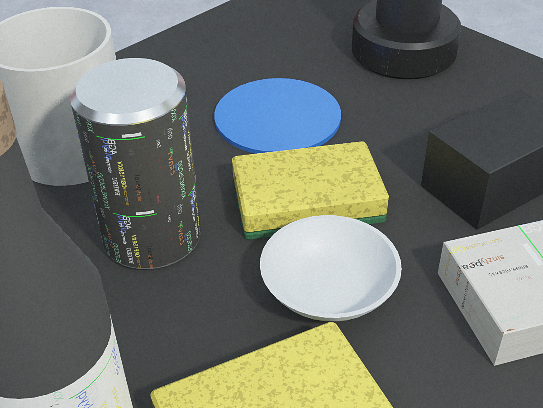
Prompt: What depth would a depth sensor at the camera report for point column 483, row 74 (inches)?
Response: Approximately 26 in

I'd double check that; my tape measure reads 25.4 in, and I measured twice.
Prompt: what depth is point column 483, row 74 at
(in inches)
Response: 25.4 in

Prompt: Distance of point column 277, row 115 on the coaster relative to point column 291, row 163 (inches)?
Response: Approximately 3.4 in

